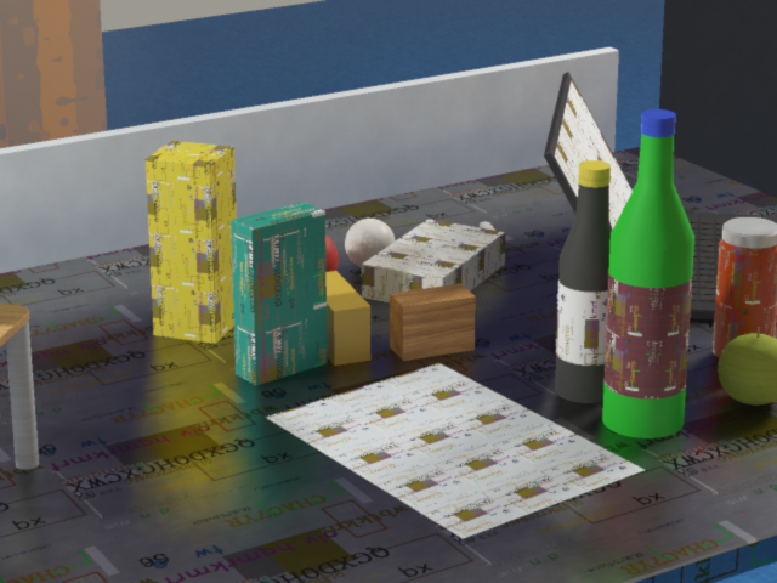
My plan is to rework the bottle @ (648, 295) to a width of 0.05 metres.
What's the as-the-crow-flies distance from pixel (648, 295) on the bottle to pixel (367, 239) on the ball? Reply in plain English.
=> That's roughly 0.5 metres.
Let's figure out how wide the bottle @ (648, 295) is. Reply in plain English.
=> About 0.07 metres across.
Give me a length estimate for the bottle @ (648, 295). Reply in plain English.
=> Estimated 0.31 metres.
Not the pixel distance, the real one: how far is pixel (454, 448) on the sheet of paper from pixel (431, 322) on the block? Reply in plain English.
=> Around 0.22 metres, point to point.
